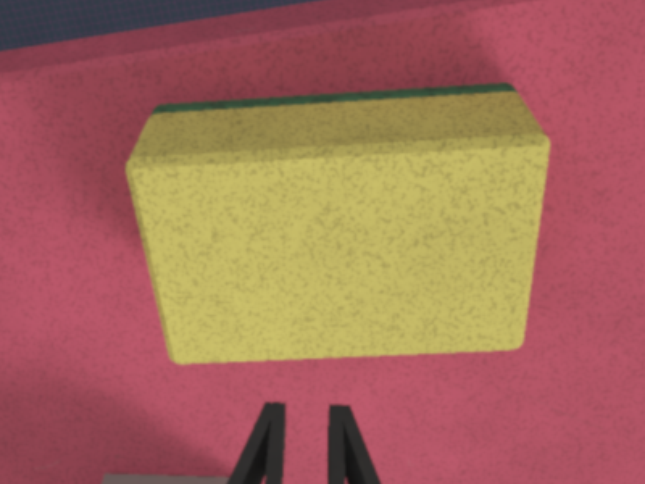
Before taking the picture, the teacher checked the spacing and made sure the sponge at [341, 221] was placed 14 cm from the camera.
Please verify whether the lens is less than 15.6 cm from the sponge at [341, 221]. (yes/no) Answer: Yes.
